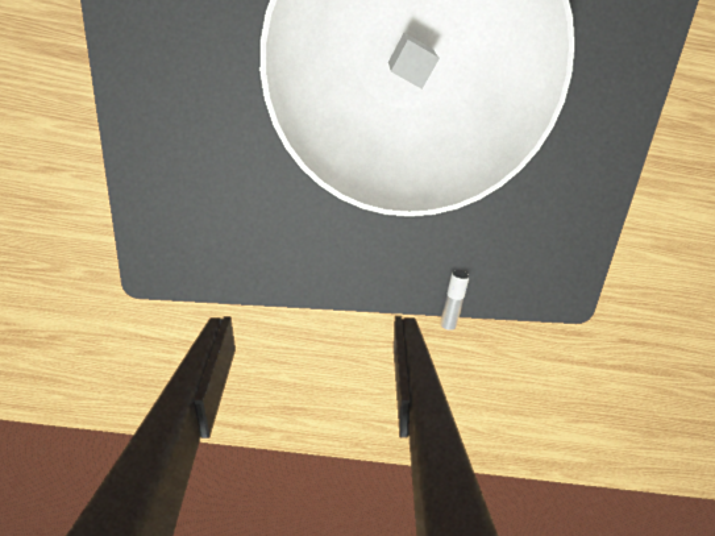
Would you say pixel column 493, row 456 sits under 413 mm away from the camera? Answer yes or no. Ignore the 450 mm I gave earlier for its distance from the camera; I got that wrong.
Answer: no
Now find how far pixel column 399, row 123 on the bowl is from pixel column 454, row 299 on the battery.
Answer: approx. 150 mm
